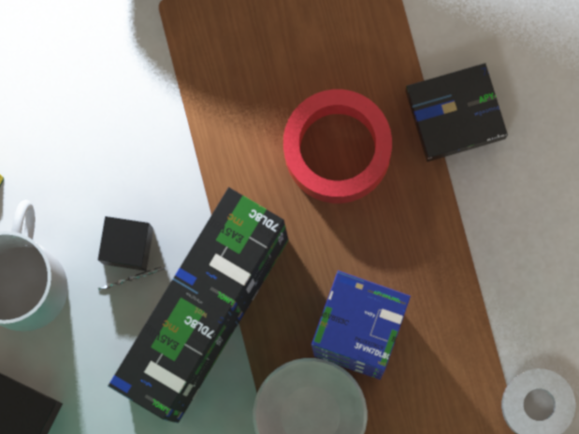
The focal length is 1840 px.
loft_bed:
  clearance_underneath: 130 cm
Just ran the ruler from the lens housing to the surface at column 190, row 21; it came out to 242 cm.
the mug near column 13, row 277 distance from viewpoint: 238 cm
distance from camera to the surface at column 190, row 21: 242 cm
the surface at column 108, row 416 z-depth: 236 cm
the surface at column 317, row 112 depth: 235 cm
